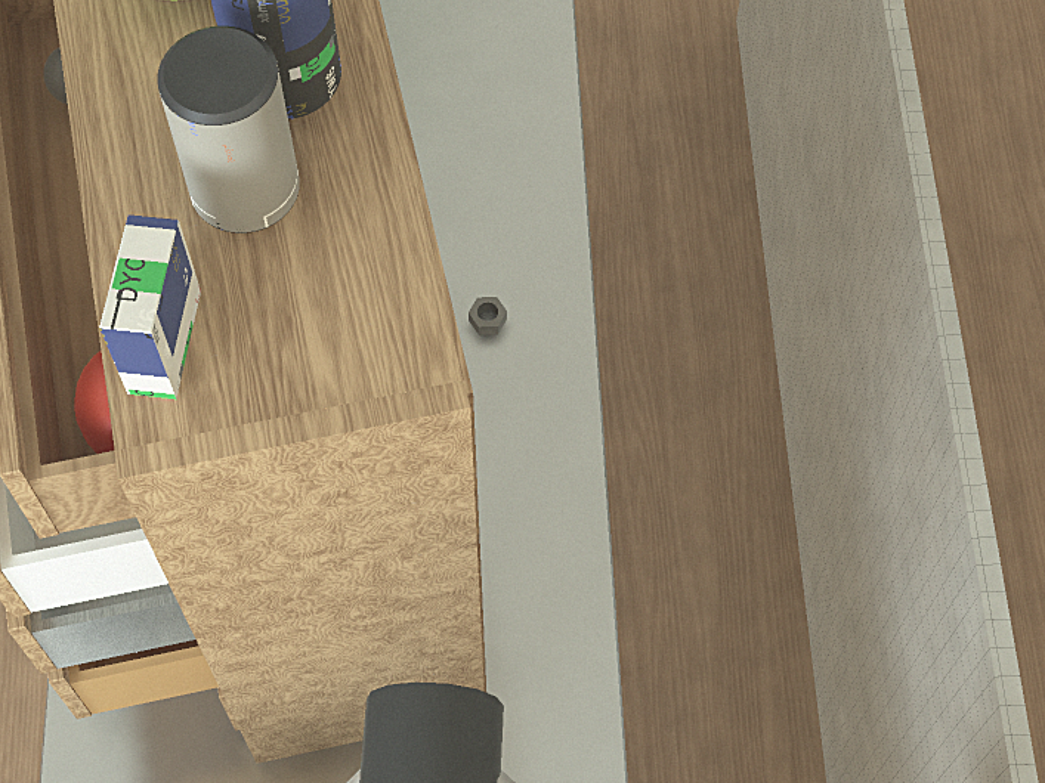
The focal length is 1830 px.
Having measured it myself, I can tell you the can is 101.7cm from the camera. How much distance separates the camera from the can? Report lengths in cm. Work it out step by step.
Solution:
Distance from the camera ≈ 101.7 cm (your figure)
No estimate is needed, so the answer is 101.7 cm.
